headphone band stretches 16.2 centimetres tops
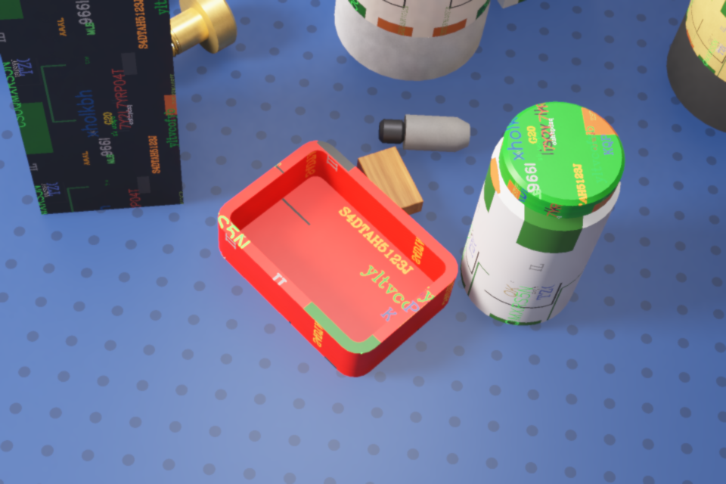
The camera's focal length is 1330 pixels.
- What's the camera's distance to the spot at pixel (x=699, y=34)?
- About 73.3 centimetres.
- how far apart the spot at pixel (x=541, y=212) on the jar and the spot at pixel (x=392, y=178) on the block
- Approximately 14 centimetres.
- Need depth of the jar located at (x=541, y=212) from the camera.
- The camera is 59.7 centimetres from the jar located at (x=541, y=212).
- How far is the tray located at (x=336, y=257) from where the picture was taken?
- Depth: 70.3 centimetres.
